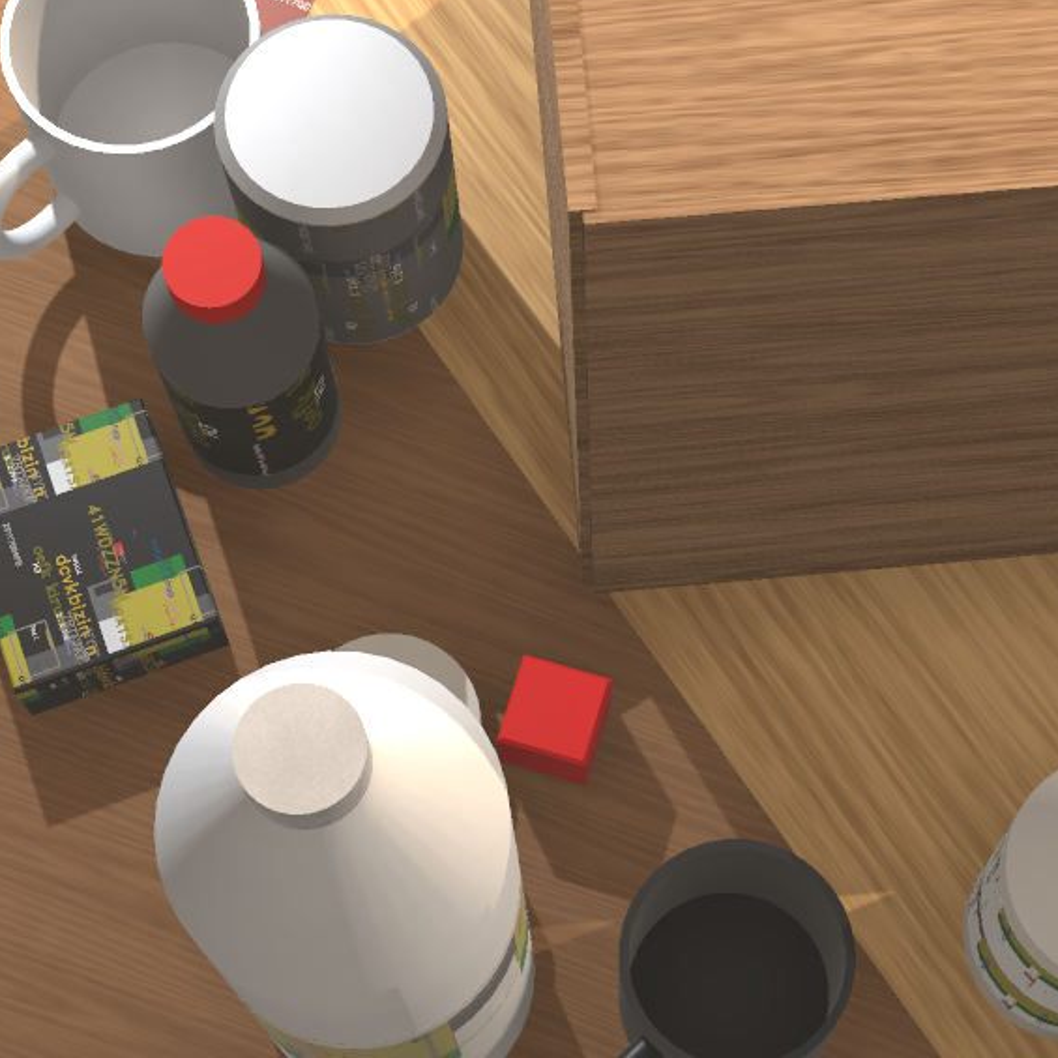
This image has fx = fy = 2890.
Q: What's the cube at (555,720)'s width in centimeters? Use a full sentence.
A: The span of the cube at (555,720) from edge to edge is 3.2cm.
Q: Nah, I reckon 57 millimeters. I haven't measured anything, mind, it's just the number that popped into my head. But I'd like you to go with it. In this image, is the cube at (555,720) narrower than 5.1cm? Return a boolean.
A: true
